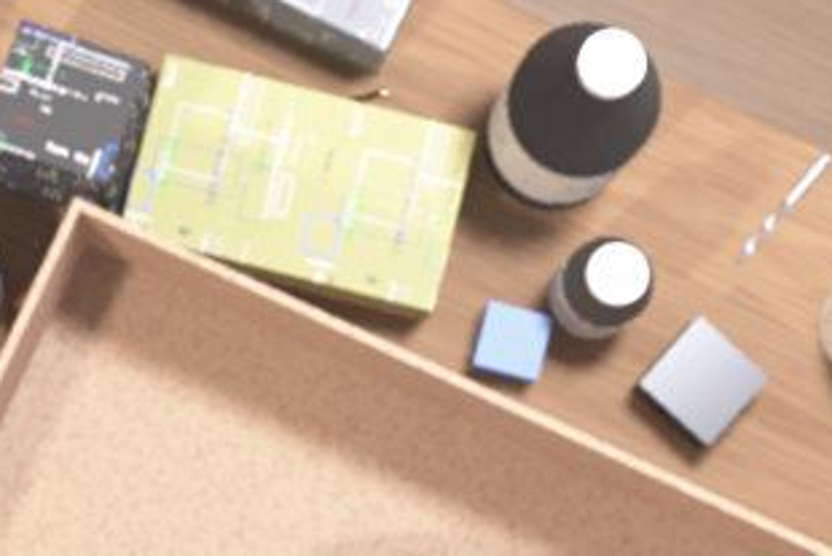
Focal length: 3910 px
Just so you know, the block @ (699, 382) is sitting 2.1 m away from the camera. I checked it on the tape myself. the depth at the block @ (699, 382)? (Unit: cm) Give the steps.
Depth = 210.0 cm, as given
Answer: 210.0 cm
